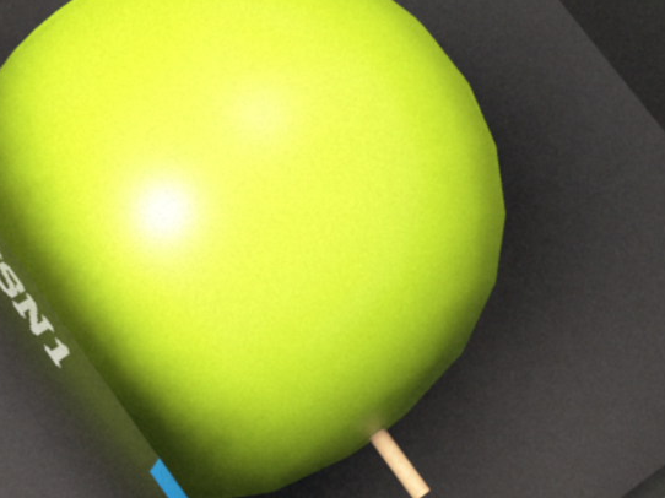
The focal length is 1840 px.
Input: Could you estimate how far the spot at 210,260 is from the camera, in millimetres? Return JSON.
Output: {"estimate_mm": 214}
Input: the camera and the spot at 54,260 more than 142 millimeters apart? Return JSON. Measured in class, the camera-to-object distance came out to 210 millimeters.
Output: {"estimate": true}
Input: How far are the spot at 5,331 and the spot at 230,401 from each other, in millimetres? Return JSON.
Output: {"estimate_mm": 38}
